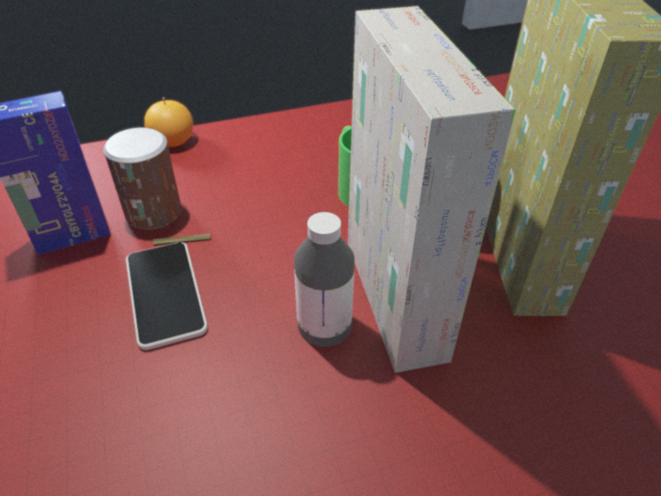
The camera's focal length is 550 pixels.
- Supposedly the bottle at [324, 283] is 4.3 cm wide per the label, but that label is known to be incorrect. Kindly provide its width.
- 5.6 cm
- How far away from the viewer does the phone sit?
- 61.8 cm
